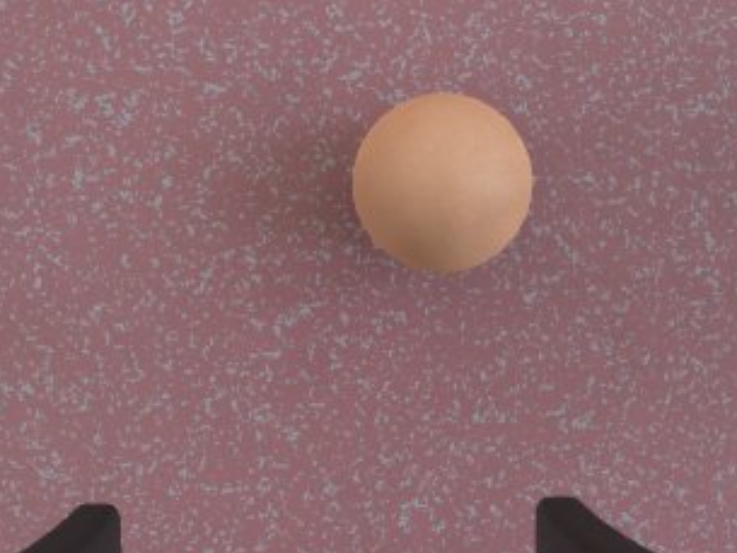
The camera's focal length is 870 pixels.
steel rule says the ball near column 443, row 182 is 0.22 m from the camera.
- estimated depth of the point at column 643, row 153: 0.273 m
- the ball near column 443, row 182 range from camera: 0.22 m
